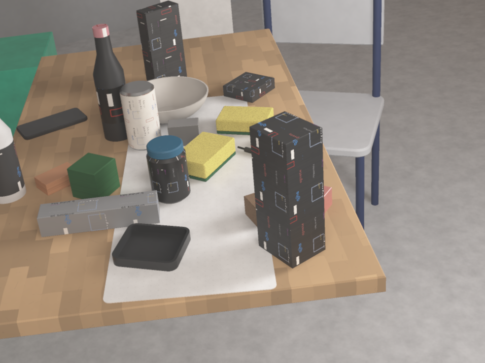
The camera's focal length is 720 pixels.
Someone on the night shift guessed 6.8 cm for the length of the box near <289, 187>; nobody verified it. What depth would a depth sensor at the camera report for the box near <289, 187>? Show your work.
True size ≈ 22.2 cm
Edges: (284, 111), (296, 266)
Size in pixels = √((296 - 284)² + (266 - 111)²) = 155 px
Distance = focal length × true size / size in pixels = 720 × 22.2 / 155 = 103.1 cm
